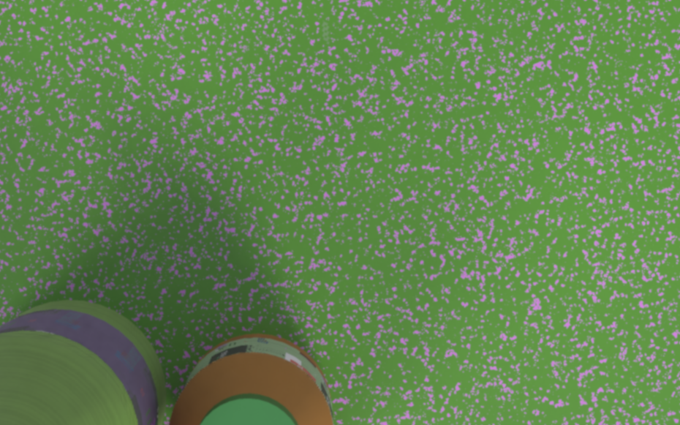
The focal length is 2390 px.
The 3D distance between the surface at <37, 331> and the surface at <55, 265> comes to 116 millimetres.
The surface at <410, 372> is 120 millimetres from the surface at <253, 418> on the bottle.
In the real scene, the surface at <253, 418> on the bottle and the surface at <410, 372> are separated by 120 millimetres, point to point.
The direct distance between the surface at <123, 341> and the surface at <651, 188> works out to 181 millimetres.
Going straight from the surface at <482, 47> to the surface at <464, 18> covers 11 millimetres.
